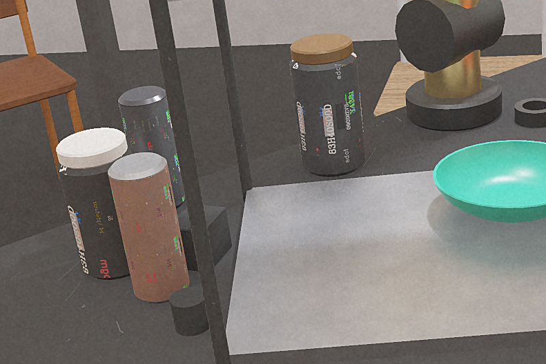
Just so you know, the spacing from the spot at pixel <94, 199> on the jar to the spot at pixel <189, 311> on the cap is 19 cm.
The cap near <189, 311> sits 99 cm from the camera.
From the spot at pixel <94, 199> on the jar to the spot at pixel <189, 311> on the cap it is 19 cm.
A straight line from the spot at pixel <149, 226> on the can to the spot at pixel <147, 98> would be 25 cm long.
